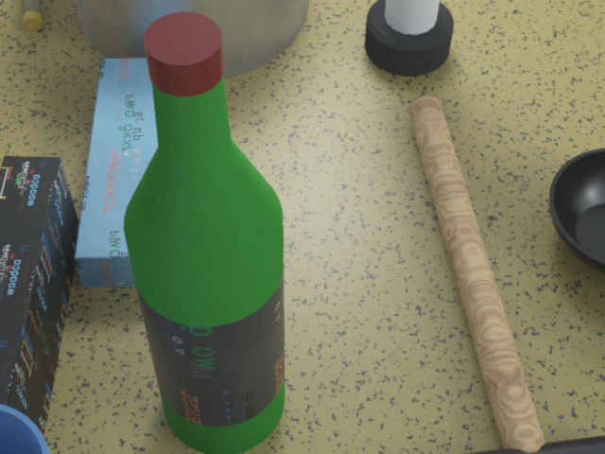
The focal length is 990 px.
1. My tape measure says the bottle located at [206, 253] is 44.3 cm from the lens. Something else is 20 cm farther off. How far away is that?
64.3 cm.
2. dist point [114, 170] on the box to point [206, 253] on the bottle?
26.5 cm.
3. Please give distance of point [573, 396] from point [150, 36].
38 cm.
